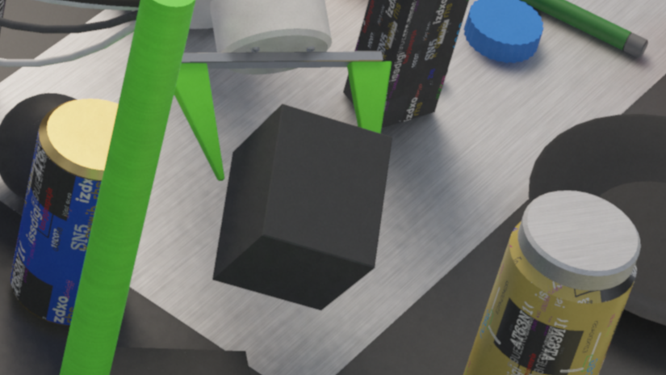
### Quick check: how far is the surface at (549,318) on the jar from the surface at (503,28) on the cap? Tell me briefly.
Around 0.38 metres.

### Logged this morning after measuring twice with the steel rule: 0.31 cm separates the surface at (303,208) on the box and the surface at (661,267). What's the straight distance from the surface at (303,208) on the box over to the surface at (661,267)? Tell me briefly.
Roughly 0.31 metres. The 0.31 cm figure must have the wrong number or unit.

